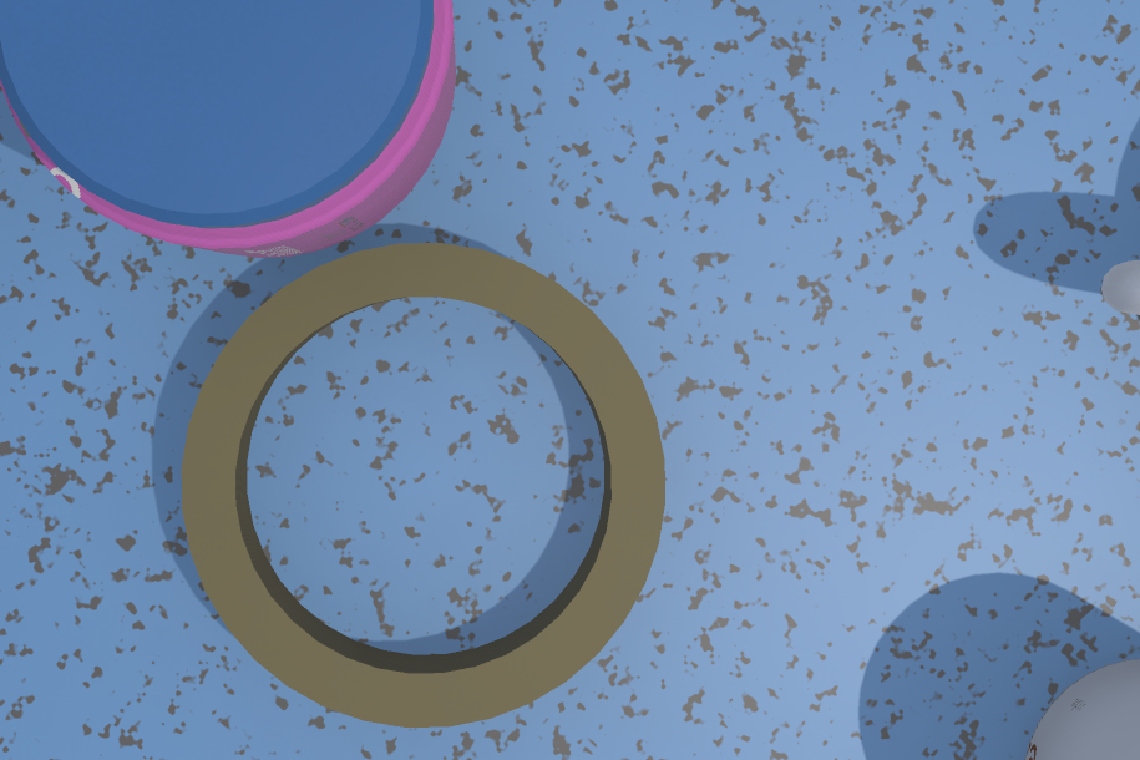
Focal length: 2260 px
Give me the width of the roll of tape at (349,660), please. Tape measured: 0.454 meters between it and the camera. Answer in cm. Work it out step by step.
Distance from the camera = 45.4 cm (from the question)
Edge pixels: (182, 485), (664, 485)
Size in pixels = 664 - 182 = 482 px
Real size = distance from the camera · size in pixels / focal length = 45.4 · 482 / 2260 = 9.7 cm
